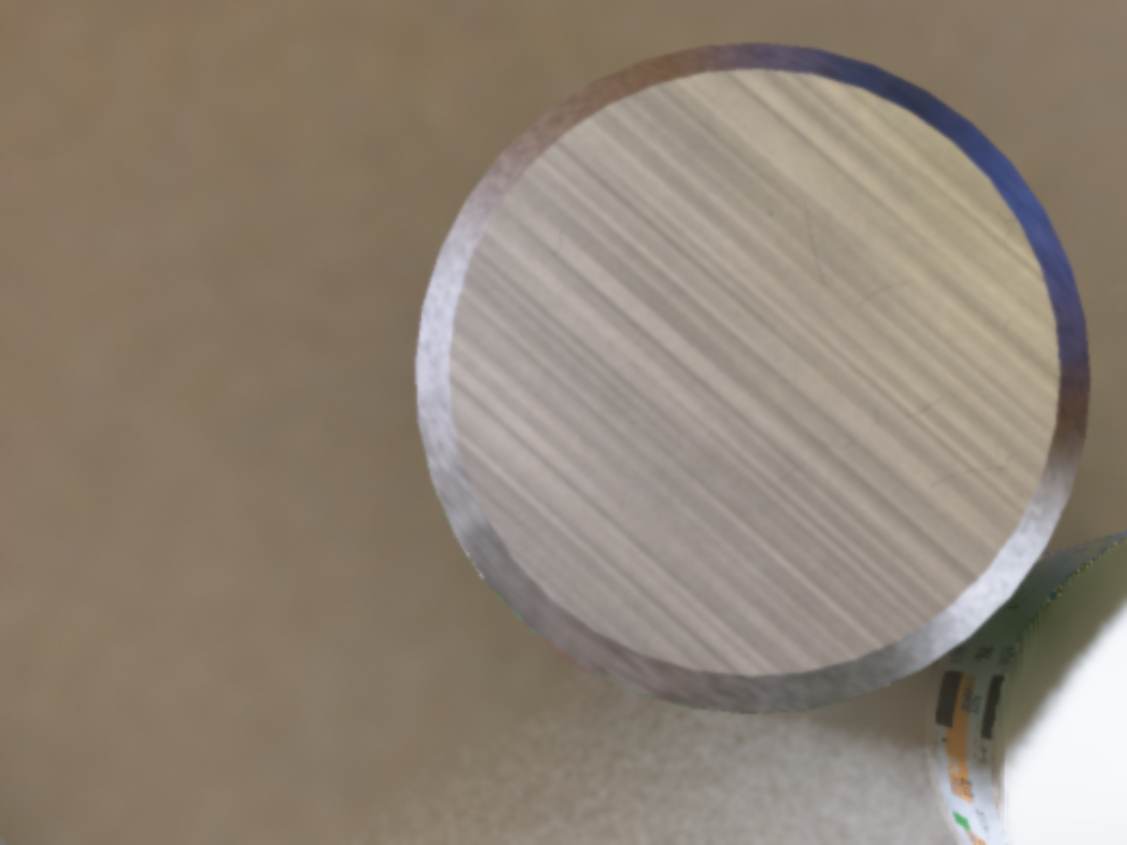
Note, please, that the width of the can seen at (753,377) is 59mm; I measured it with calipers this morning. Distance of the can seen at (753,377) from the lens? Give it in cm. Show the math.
Actual size = 5.9 cm, as given
Edges: (515, 140), (991, 616)
Size in the image = √((991 - 515)² + (616 - 140)²) = 673 px
Focal length ≈ 2370 px
Distance = focal length × actual size / size in the image = 2370 × 5.9 / 673 = 20.8 cm
